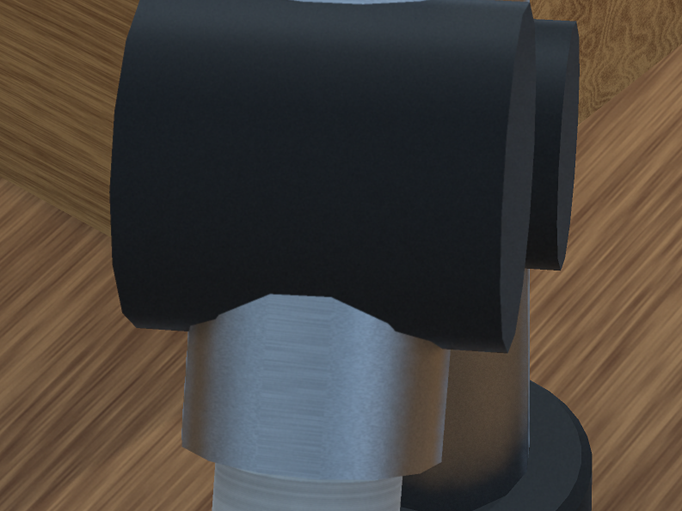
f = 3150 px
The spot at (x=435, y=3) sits 0.75 metres from the camera.
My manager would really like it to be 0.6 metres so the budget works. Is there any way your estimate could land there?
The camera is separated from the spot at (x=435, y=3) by 0.75 metres.
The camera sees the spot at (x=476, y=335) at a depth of 0.74 metres.
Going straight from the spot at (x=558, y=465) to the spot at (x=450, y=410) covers 0.07 metres.
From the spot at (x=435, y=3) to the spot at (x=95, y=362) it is 0.54 metres.
